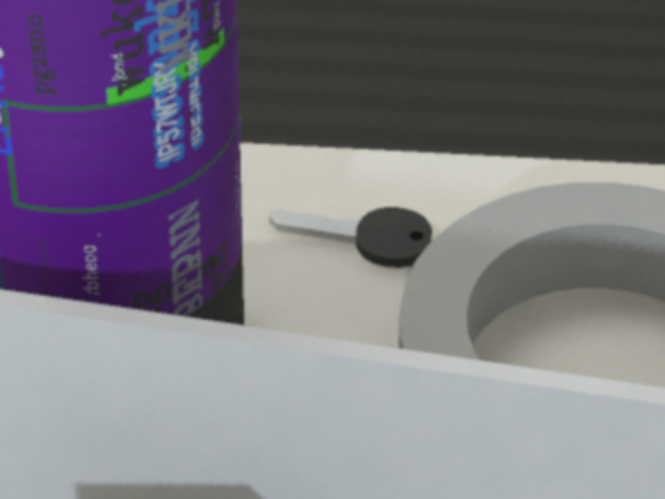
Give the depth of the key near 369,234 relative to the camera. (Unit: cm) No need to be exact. 66 cm
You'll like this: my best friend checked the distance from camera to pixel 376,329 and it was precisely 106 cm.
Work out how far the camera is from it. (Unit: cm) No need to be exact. 106 cm
